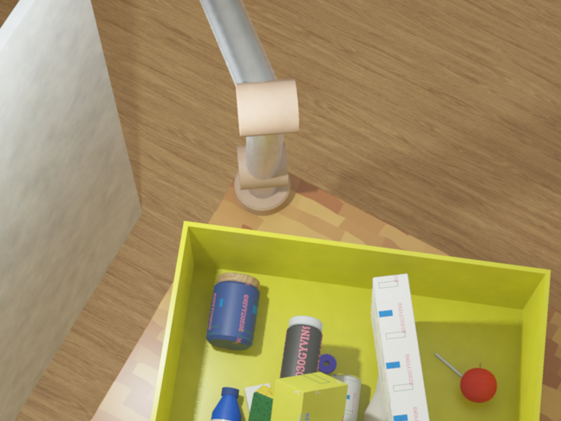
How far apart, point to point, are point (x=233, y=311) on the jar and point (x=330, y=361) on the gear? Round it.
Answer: Around 0.2 m.
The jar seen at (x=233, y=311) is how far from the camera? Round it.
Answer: Around 2.4 m.
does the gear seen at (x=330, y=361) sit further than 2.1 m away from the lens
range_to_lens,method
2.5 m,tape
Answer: Yes.
